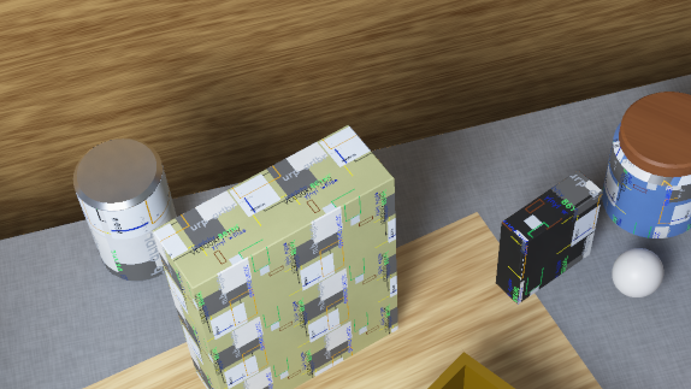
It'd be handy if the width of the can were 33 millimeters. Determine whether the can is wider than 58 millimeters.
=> yes
